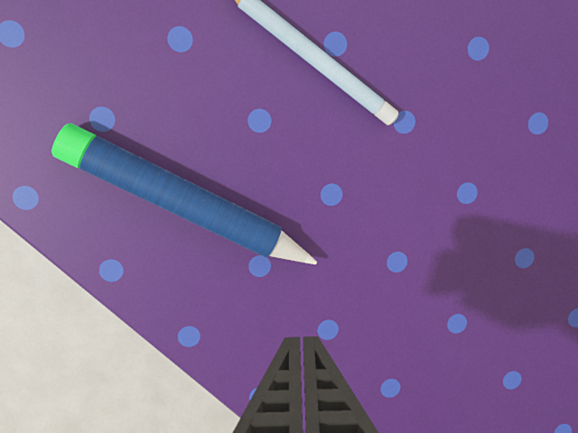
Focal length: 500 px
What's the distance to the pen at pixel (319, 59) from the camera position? 239 millimeters
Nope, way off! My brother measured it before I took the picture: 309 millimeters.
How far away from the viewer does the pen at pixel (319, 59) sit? 309 millimeters
